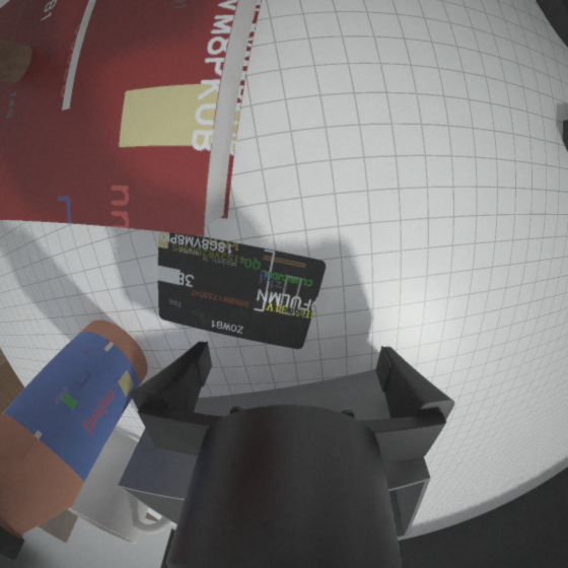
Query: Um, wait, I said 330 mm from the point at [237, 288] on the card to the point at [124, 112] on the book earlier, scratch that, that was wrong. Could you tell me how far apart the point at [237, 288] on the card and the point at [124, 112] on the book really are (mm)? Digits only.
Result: 97
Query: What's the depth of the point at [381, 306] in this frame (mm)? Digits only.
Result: 136
